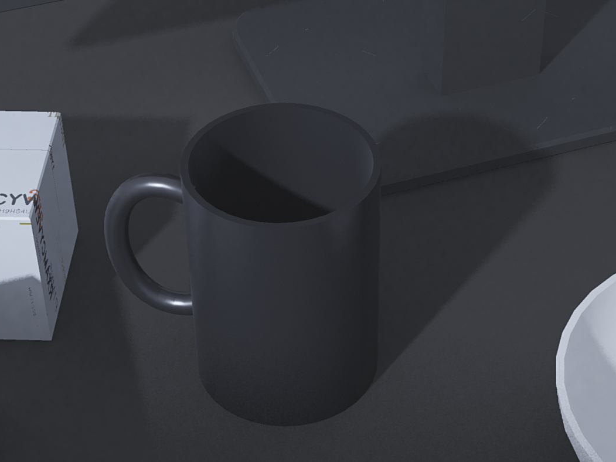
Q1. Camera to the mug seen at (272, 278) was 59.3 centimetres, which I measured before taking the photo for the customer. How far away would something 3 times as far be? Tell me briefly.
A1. Going by the figure you gave, it's 177.9 centimetres.

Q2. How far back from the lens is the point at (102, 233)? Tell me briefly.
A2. Depth: 74 centimetres.

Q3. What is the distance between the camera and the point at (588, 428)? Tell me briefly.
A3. 61 centimetres.

